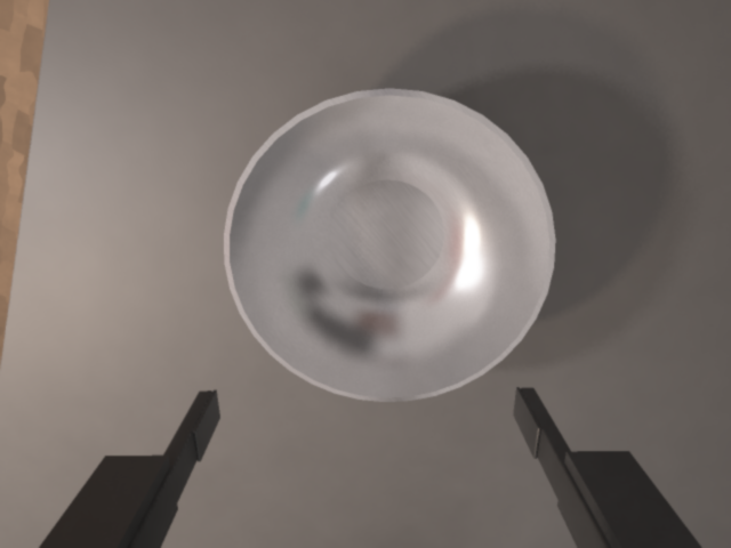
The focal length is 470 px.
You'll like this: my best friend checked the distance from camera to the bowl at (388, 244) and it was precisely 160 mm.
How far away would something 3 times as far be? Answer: Going by the figure you gave, it's 480 mm.
